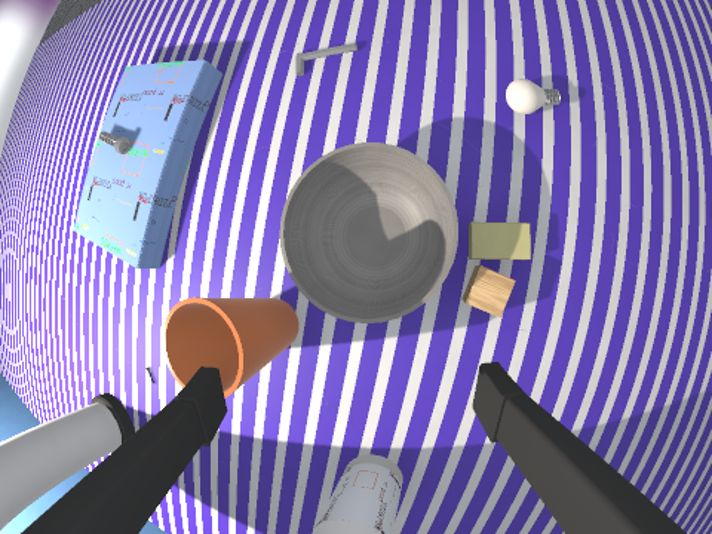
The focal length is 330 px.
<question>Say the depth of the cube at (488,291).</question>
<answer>In camera coordinates, the cube at (488,291) has a depth of 22.1 cm.</answer>
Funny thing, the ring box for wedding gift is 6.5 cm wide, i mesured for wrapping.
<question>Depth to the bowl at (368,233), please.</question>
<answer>The bowl at (368,233) has a depth from the camera of 26.4 cm.</answer>
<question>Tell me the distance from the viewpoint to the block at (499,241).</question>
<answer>The block at (499,241) is at a depth of 22.8 cm.</answer>
